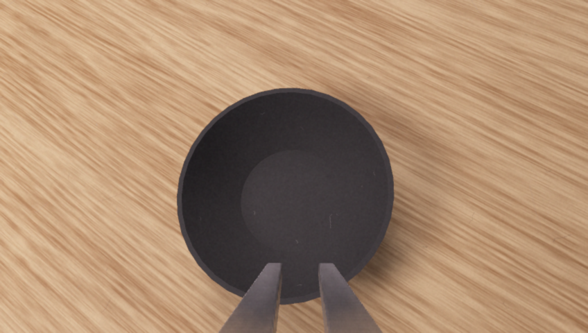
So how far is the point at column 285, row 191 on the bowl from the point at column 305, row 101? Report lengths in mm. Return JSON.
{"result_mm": 58}
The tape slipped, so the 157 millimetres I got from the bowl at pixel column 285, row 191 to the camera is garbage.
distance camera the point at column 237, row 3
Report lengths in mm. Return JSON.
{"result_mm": 296}
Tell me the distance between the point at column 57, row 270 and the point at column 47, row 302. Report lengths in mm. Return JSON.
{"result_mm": 21}
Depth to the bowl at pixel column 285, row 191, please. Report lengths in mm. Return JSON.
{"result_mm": 243}
